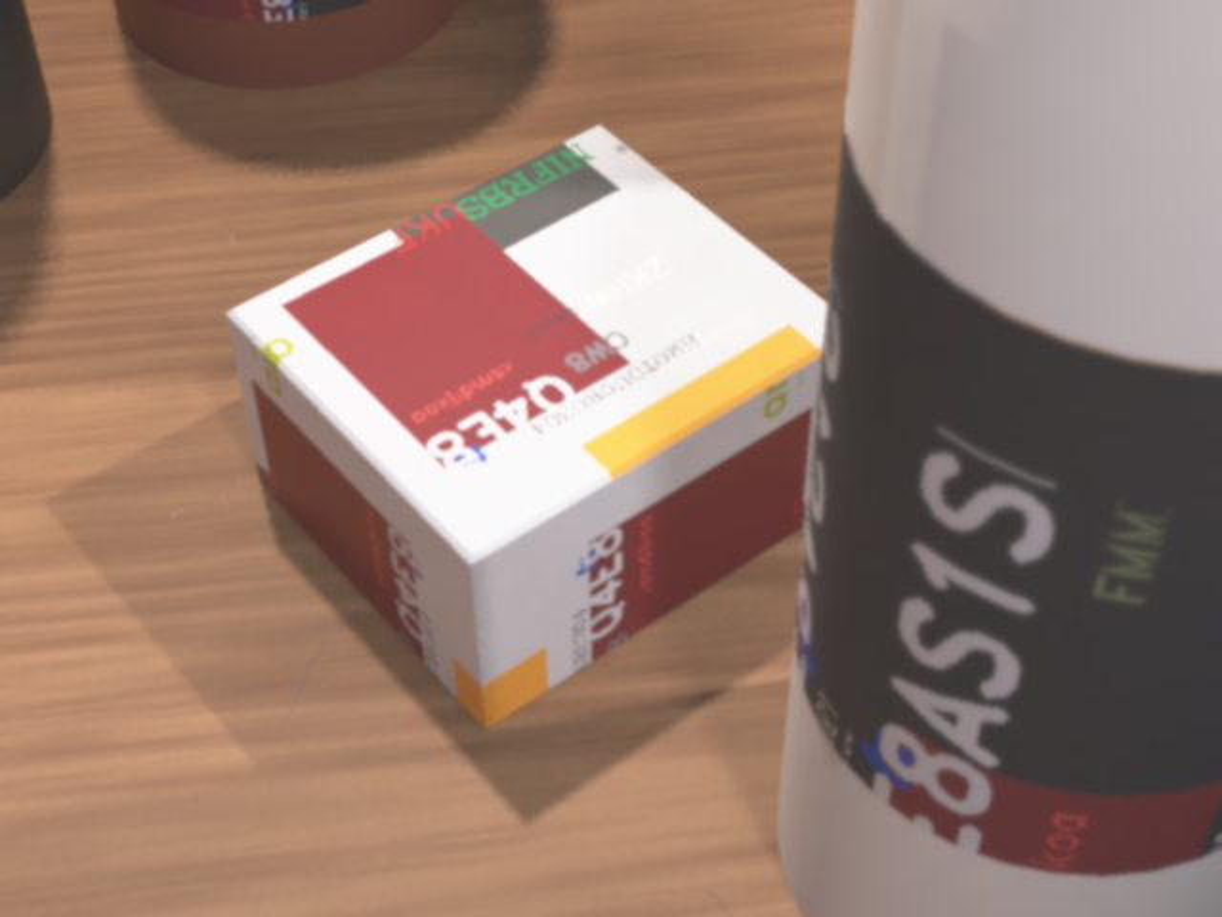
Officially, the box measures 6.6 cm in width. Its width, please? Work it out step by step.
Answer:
True span = 6.6 cm (as stated)
So the width is 6.6 cm.
